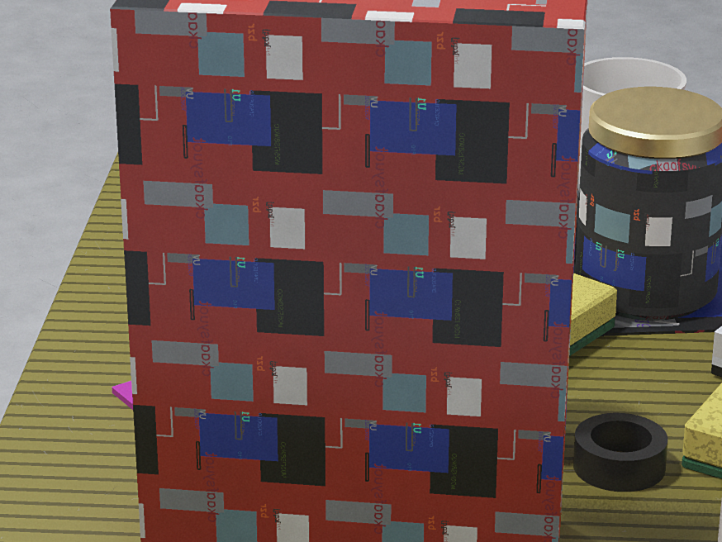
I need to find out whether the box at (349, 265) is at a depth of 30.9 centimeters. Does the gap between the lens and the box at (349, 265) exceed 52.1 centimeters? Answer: yes
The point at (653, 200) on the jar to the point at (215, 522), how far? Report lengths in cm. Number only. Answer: 34.6
